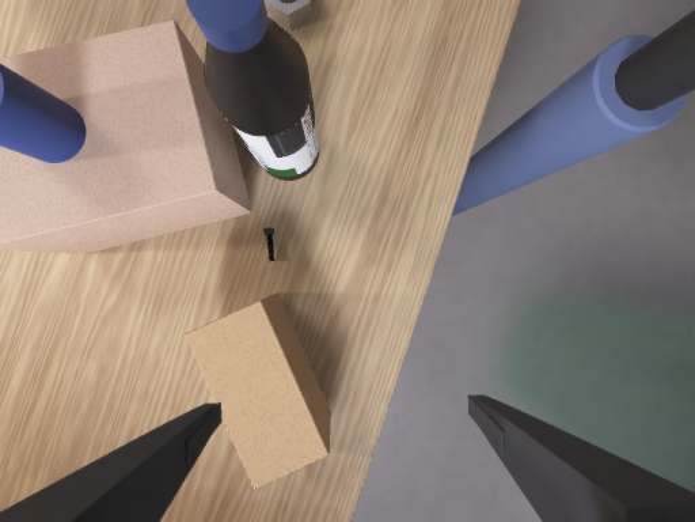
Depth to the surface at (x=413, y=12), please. 31.4 centimeters
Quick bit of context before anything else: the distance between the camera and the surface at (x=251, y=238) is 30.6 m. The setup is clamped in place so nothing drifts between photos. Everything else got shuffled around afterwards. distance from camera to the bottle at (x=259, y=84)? 16.4 centimeters
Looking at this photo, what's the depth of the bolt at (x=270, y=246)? 30 centimeters
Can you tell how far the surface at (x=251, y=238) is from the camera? Roughly 30.6 centimeters. The 30.6 m figure must have the wrong number or unit.
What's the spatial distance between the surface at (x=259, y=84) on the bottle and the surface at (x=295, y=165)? 10.4 centimeters
